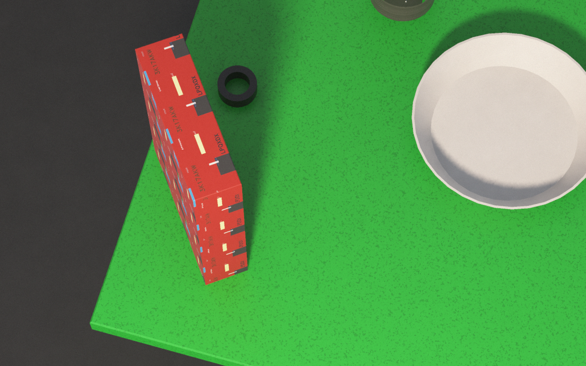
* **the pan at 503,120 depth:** 2.06m
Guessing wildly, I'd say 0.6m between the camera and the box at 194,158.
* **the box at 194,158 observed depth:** 1.74m
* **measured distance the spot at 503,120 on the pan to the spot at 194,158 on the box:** 0.5m
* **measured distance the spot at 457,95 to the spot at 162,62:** 0.46m
